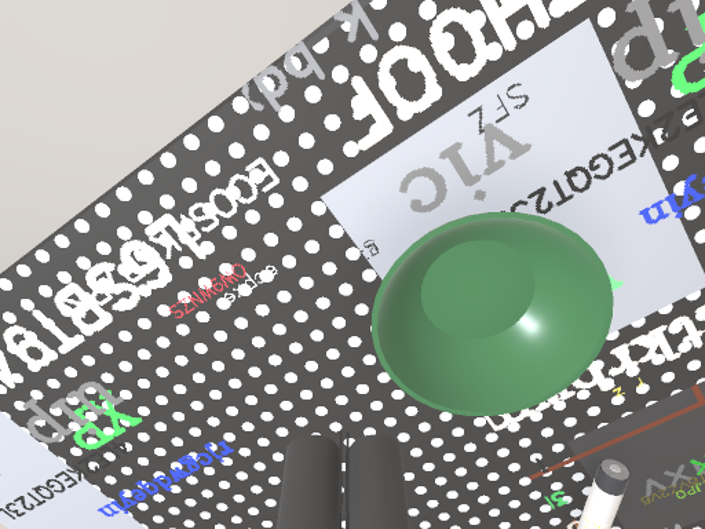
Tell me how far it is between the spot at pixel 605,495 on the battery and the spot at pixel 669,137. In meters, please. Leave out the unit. 0.223
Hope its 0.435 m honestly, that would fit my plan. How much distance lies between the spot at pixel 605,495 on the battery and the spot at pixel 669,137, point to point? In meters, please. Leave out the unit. 0.223
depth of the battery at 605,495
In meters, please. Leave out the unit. 0.332
